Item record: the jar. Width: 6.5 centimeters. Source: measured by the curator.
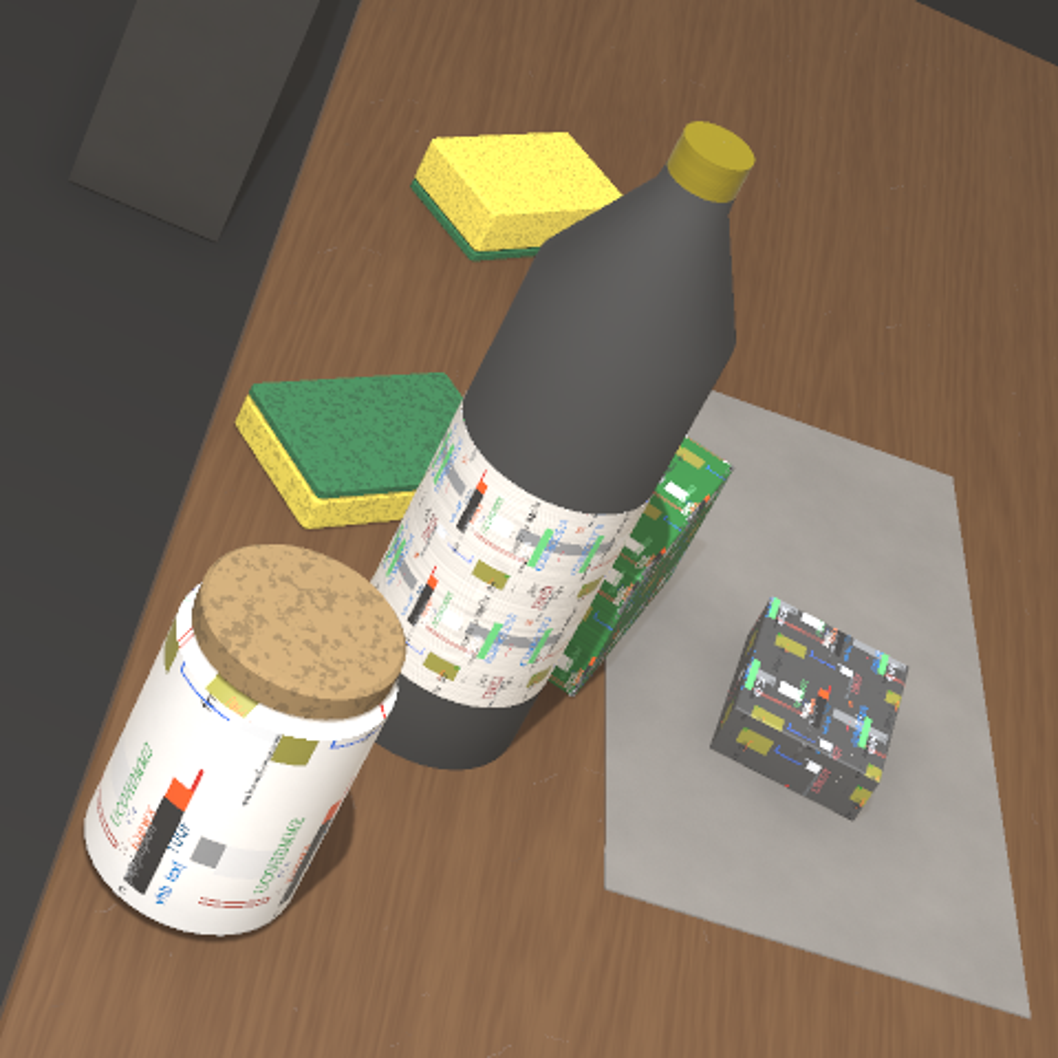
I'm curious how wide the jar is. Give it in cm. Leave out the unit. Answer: 6.5
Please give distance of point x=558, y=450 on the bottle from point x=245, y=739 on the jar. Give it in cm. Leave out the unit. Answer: 13.8
